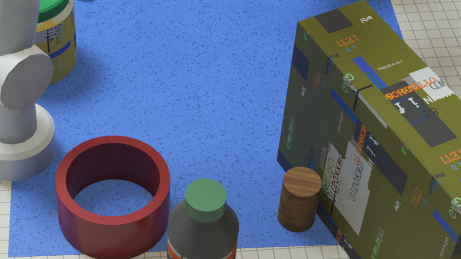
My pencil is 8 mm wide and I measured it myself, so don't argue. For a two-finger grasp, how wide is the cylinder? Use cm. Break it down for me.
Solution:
Depth: about 82.4 cm
Endpoints: (280, 196), (317, 202)
Size in pixels = sqrt((317 - 280)^2 + (202 - 196)^2) = 37 px
Focal length: about 1030 px
True size = depth * size in pixels / focal length = 82.4 * 37 / 1030 = 3.0 cm
